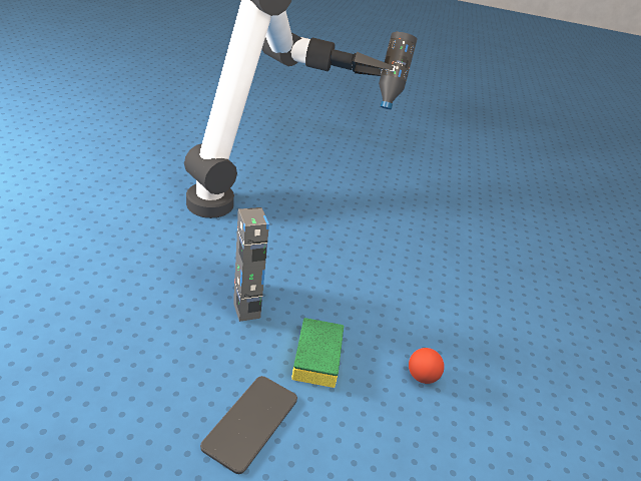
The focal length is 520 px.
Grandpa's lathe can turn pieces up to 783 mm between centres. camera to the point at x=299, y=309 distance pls ~954 mm
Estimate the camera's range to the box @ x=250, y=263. ~836 mm
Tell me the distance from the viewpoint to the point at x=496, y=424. ~811 mm
